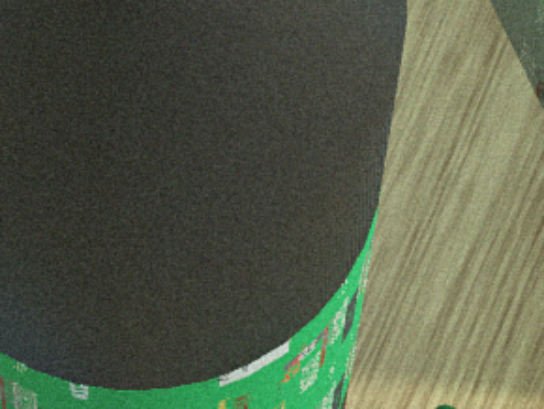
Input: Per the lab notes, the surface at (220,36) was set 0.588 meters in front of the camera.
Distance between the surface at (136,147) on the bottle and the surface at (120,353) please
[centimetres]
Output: 6.6 cm.
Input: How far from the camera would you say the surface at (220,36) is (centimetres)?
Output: 58.8 cm.
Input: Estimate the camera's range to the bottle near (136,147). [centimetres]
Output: 59.8 cm.
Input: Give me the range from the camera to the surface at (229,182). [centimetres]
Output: 60.6 cm.
